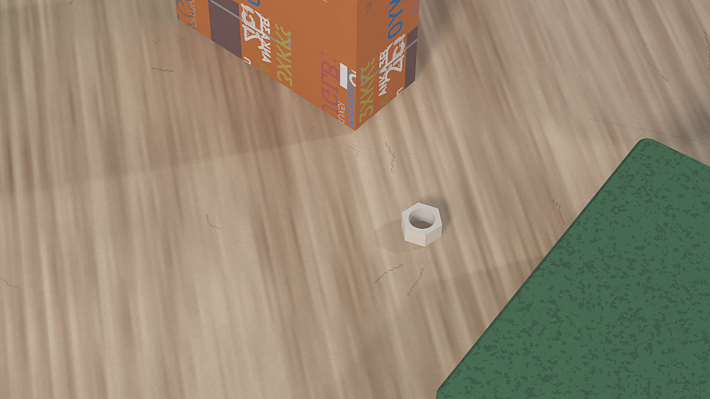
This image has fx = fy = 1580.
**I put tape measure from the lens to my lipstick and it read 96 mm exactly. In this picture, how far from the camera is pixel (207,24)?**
453 mm

